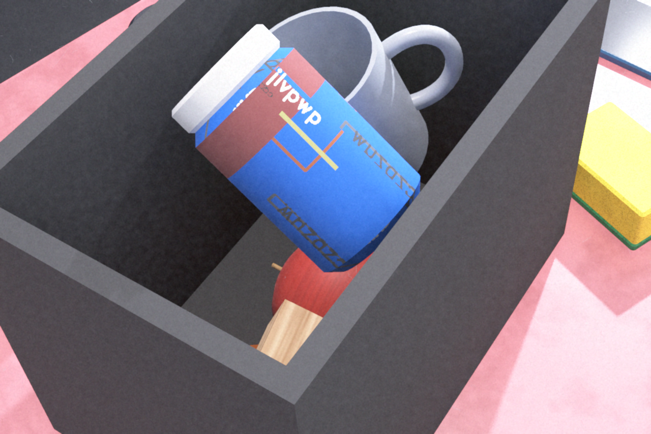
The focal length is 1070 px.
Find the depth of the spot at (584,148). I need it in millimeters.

About 732mm

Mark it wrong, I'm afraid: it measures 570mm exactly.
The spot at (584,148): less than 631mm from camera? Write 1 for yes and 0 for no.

1

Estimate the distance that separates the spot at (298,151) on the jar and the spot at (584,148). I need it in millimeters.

About 244mm

